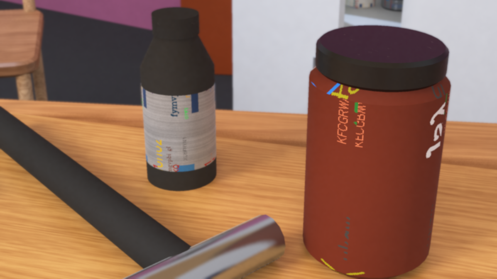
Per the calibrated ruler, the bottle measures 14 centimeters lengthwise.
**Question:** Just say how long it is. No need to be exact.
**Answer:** 14 centimeters

